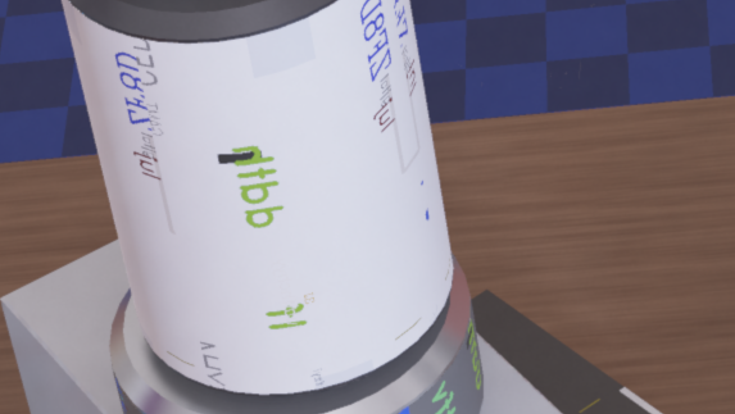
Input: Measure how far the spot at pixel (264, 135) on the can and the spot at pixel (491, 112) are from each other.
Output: 147.8 cm
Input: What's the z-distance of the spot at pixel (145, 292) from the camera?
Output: 85.3 cm
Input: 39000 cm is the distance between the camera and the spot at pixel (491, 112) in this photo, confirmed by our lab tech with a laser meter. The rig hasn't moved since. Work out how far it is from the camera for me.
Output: Roughly 227.8 cm. The 39000 cm figure must have the wrong number or unit.
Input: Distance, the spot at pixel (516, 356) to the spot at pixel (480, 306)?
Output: 2.3 cm
